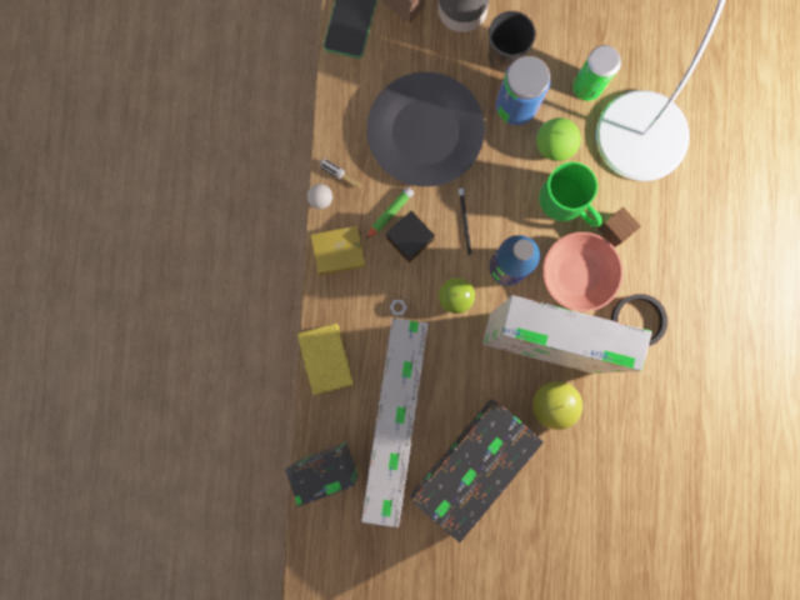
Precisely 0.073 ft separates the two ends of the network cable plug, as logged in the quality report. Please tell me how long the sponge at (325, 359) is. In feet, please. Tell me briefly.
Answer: The true length of the sponge at (325, 359), not its pixel size, is 0.3 ft.
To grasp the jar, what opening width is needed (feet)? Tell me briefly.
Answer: In reality, the jar is 0.2 ft wide.
